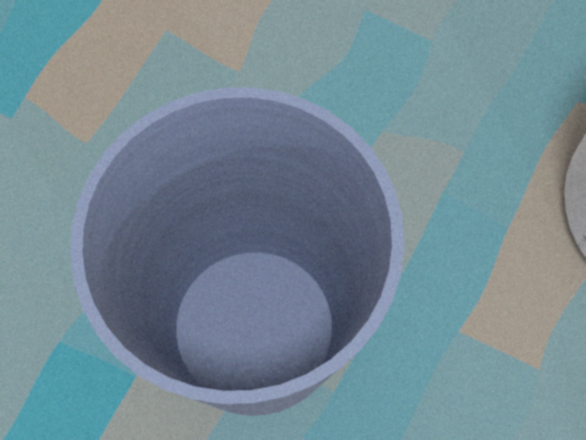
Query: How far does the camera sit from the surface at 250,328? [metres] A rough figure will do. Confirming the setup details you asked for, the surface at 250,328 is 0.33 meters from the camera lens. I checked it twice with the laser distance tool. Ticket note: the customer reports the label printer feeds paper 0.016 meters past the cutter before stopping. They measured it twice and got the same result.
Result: 0.33 meters
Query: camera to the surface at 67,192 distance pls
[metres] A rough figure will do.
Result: 0.35 meters
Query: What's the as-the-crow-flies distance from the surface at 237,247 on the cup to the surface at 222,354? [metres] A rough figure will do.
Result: 0.04 meters
